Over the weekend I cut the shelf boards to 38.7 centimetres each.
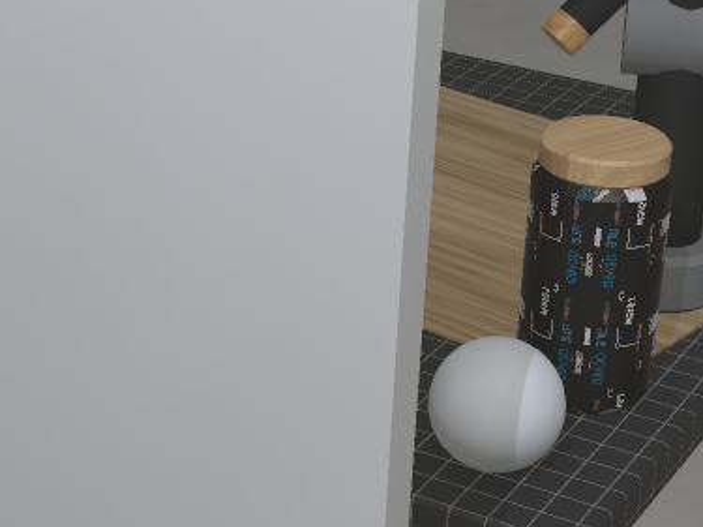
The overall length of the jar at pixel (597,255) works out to 15.2 centimetres.
